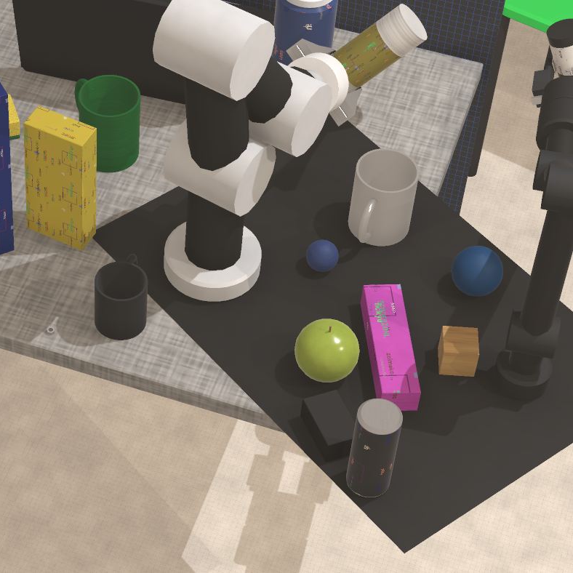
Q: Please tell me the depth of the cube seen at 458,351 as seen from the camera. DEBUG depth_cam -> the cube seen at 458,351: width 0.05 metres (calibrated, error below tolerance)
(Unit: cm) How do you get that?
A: Actual size ≈ 5.0 cm (as stated)
Edges: (437, 349), (478, 352)
Size in pixels = √((478 - 437)² + (352 - 349)²) = 41 px
Focal length ≈ 1910 px
Depth = focal length × actual size / size in pixels = 1910 × 5.0 / 41 = 232.9 cm
